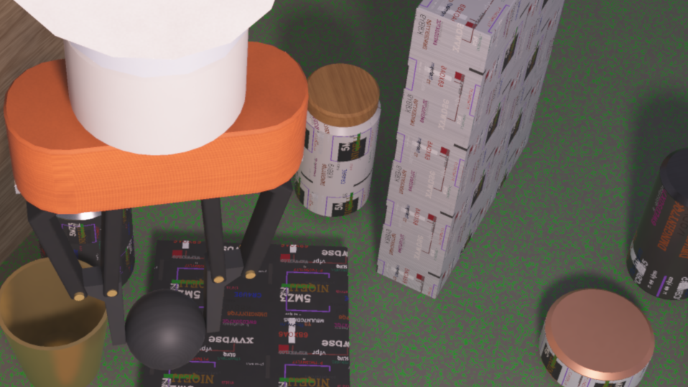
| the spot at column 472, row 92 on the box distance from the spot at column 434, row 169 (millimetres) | 93 |
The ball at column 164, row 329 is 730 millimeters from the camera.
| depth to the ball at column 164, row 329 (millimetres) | 730 |
